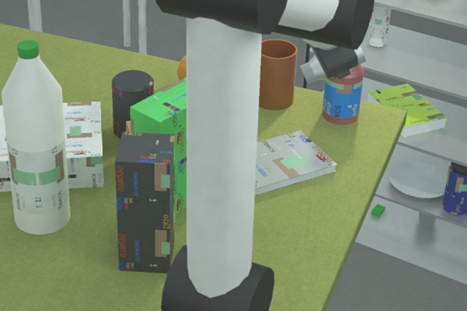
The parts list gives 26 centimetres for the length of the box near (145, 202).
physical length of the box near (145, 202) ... 26 centimetres
